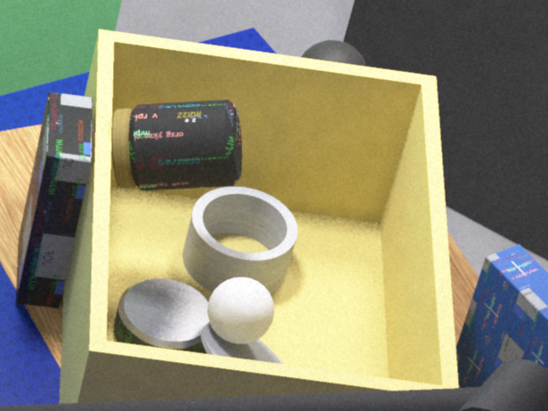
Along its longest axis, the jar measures 0.11 metres.
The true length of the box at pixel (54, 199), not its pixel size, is 0.19 metres.
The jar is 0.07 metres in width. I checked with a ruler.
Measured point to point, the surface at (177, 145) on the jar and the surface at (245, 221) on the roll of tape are 0.21 metres apart.
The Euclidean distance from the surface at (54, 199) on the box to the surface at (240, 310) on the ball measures 0.18 metres.
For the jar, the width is 0.07 metres.
